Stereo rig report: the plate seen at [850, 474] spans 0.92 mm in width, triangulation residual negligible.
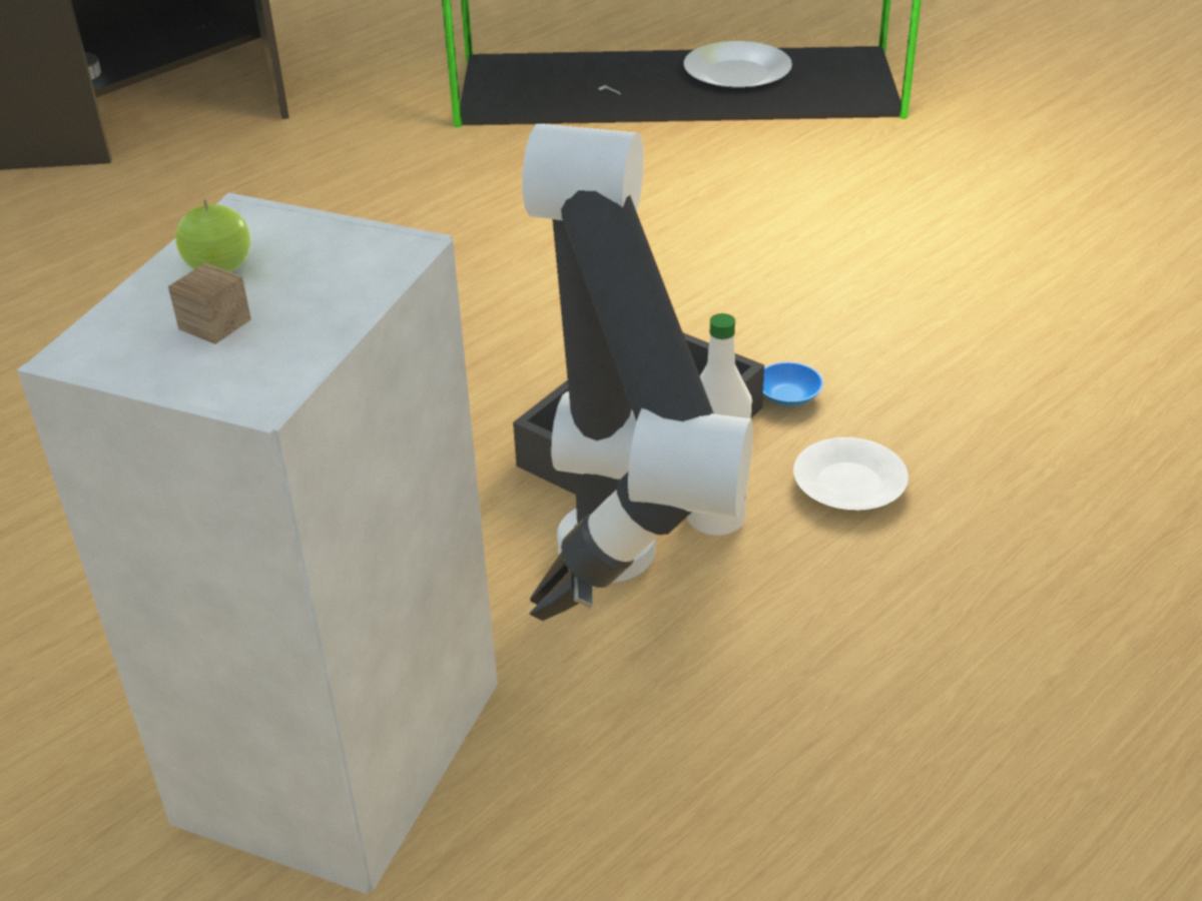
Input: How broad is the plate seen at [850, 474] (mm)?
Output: Roughly 146 mm. The 0.92 mm figure must have the wrong number or unit.
